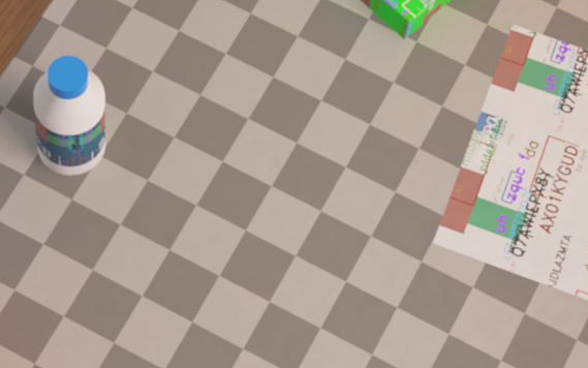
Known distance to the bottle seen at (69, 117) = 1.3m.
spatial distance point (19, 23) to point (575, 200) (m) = 1.1
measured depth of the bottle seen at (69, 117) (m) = 1.3
